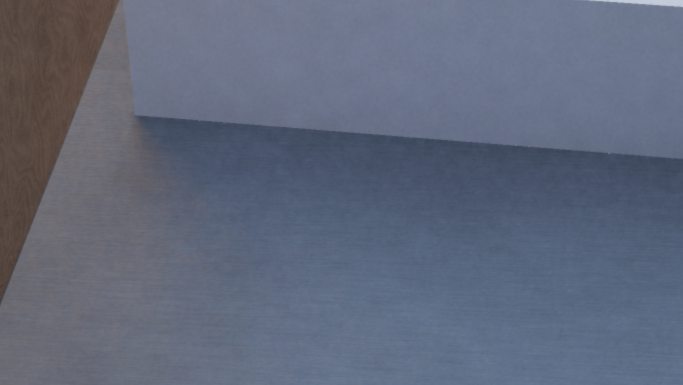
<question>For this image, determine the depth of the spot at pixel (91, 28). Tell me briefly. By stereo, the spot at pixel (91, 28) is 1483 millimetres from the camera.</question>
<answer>1483 millimetres.</answer>
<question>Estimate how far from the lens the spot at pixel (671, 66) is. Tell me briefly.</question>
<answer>982 millimetres.</answer>
